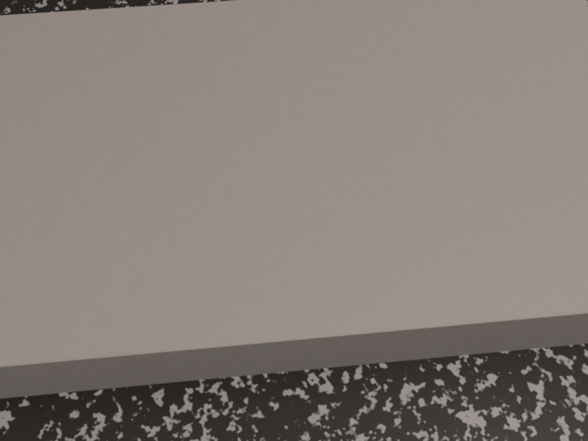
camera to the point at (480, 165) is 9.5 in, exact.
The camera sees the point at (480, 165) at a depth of 9.5 in.
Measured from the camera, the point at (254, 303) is 8.4 in away.
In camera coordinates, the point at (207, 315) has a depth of 8.4 in.
